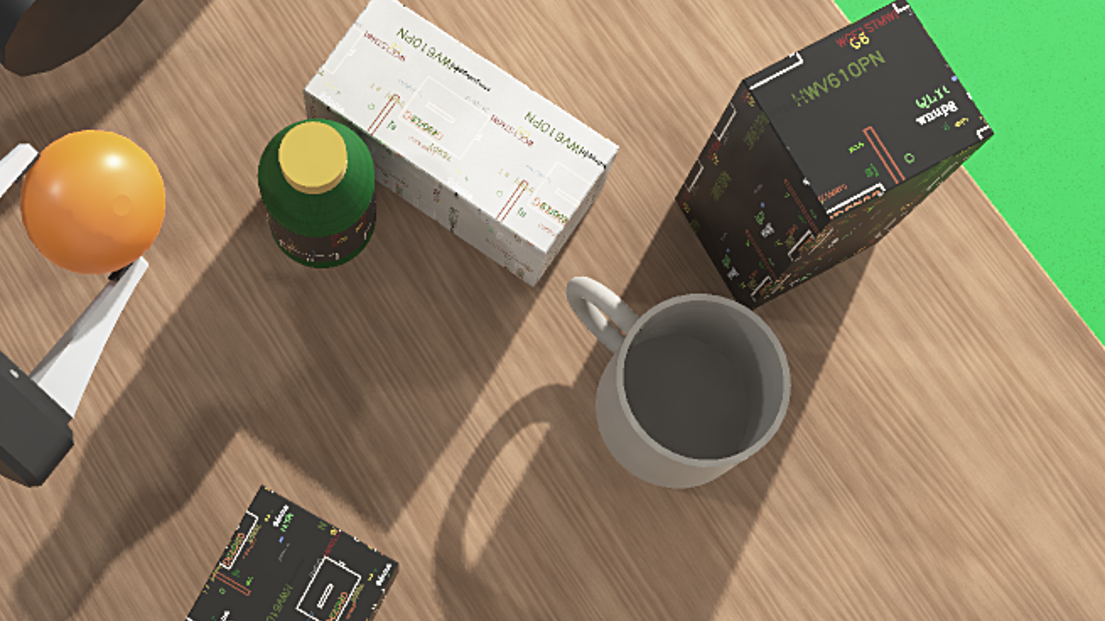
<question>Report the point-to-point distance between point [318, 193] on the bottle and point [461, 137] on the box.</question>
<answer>The distance is about 7.8 cm.</answer>
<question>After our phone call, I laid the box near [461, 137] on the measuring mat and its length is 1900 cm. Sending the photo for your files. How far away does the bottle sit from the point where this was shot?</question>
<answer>Approximately 83.5 cm.</answer>
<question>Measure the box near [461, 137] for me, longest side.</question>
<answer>Roughly 14 cm. The 1900 cm figure must have the wrong number or unit.</answer>
